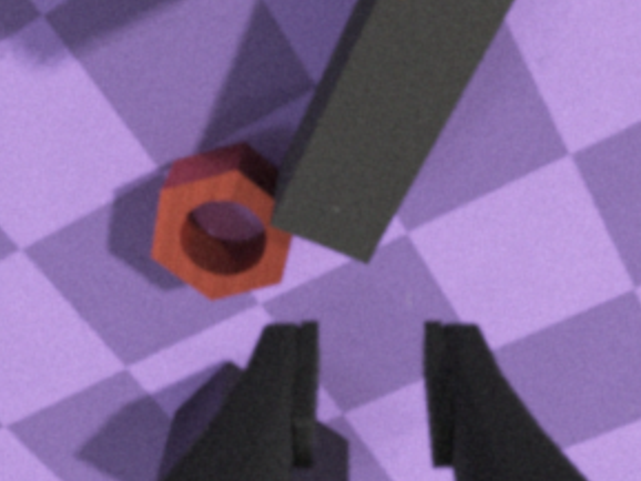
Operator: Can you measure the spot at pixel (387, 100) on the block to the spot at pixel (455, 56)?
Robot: 0.016m
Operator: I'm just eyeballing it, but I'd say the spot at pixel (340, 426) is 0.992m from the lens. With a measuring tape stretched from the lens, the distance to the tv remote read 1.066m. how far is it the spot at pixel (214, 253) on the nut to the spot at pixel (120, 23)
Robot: 0.06m
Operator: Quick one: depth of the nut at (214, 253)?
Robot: 0.219m
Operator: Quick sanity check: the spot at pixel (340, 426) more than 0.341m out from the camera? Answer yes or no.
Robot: No
